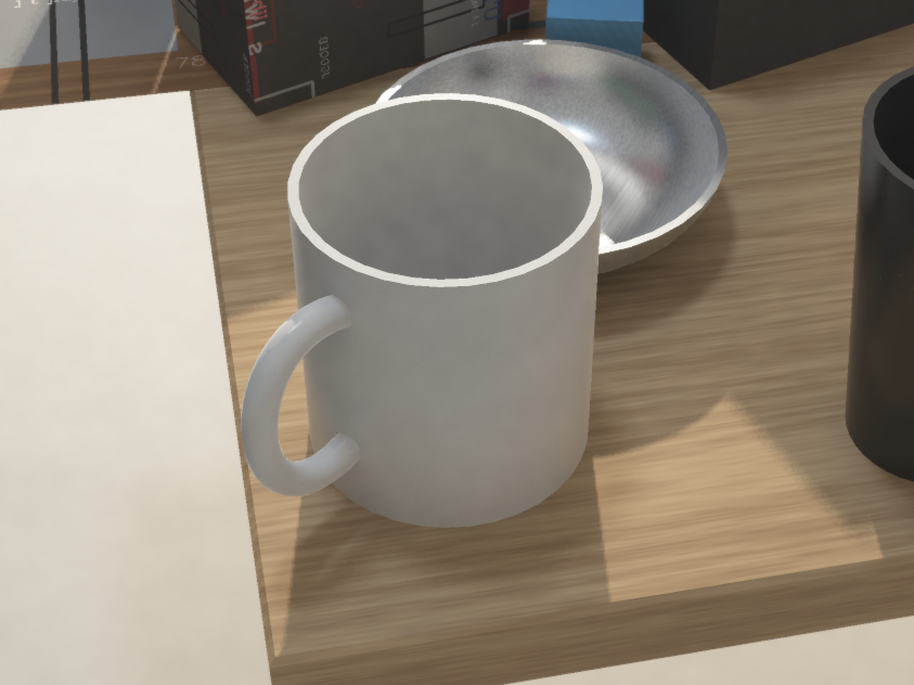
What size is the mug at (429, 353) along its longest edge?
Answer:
about 12.7 cm
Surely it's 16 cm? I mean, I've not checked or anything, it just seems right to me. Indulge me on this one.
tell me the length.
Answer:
about 12.7 cm
